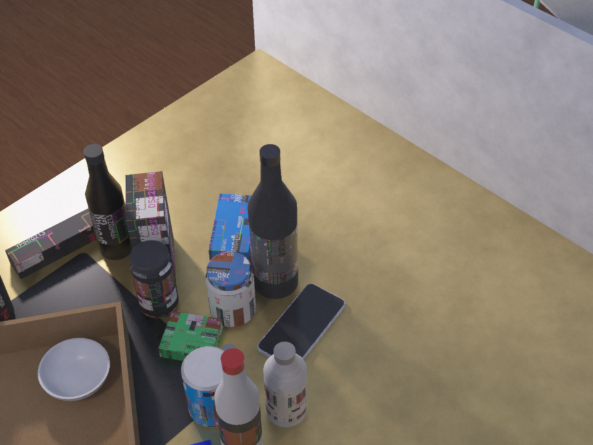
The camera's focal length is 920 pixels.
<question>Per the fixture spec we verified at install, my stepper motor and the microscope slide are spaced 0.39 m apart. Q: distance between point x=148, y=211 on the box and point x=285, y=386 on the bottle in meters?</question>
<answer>0.36</answer>
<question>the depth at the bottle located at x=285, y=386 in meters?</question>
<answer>1.27</answer>
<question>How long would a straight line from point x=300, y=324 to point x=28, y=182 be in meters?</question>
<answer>1.7</answer>
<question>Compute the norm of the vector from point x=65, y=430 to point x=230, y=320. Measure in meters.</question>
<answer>0.3</answer>
